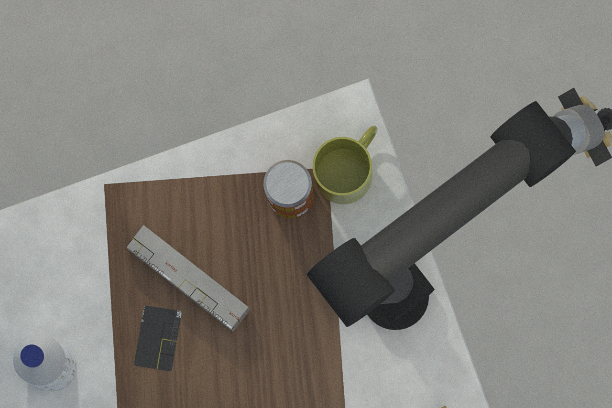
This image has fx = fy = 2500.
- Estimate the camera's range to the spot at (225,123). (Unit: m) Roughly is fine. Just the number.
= 4.3
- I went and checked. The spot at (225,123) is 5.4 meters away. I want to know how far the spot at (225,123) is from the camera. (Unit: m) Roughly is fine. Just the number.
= 5.4
